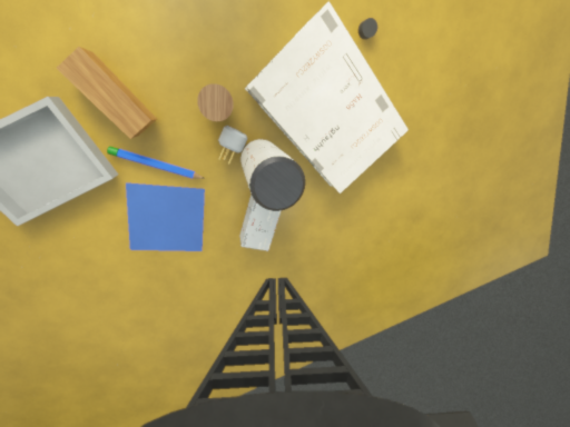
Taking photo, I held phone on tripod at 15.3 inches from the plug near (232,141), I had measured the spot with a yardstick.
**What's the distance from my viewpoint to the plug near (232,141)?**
15.3 inches

